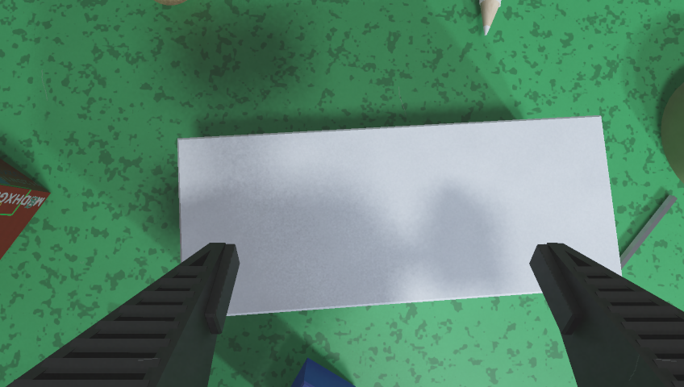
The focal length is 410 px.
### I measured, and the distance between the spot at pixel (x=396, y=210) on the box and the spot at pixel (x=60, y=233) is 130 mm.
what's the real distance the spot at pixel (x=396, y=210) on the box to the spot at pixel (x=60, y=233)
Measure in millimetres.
130

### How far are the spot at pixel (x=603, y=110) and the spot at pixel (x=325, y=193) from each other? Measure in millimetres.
129

